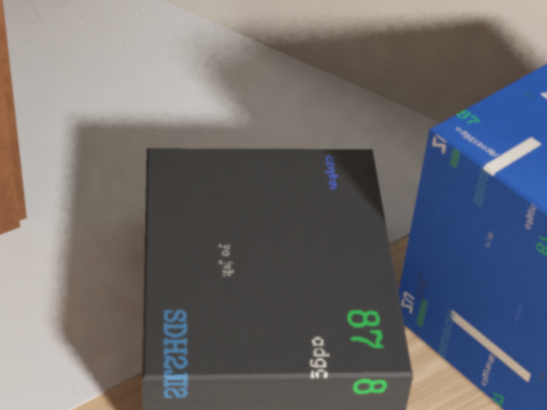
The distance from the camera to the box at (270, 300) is 13 in.
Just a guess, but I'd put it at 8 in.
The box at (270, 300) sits 13 in from the camera.
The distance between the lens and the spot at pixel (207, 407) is 13 in.
